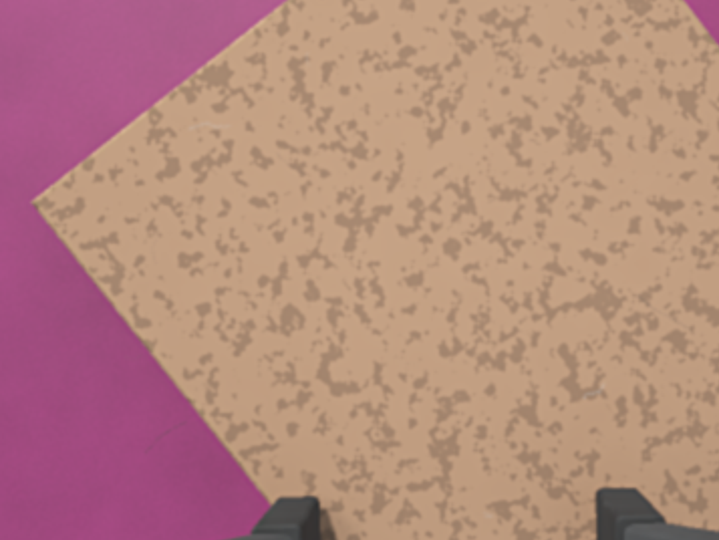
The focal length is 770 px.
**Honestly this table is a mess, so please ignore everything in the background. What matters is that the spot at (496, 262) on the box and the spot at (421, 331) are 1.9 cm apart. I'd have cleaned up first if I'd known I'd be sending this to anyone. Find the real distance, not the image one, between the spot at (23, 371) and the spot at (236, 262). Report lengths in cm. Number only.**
5.8

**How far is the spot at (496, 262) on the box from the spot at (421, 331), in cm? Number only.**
1.9

